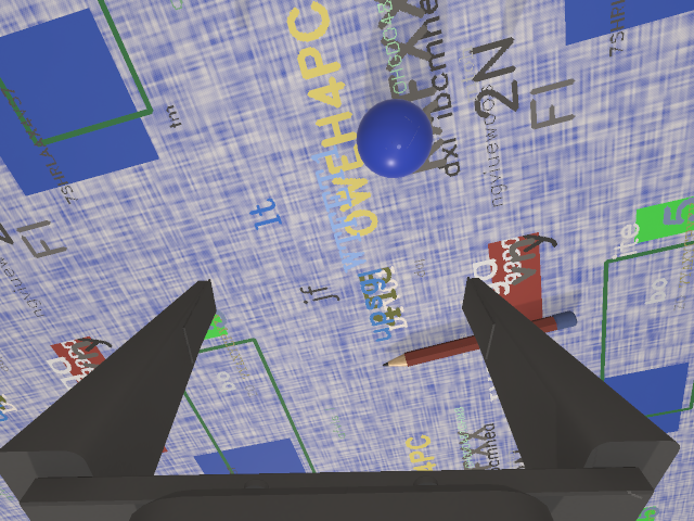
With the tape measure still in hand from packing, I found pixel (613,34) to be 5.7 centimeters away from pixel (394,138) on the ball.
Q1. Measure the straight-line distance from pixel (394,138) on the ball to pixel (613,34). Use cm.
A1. 5.7 centimeters

